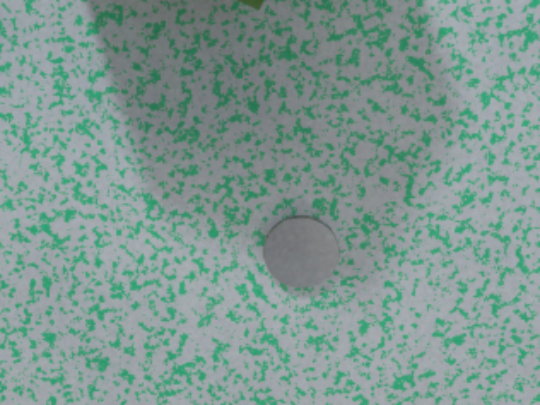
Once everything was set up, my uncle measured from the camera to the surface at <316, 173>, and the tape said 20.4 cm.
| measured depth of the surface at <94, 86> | 19.8 cm |
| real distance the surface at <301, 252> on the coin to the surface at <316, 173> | 2.2 cm |
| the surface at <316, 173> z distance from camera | 20.4 cm |
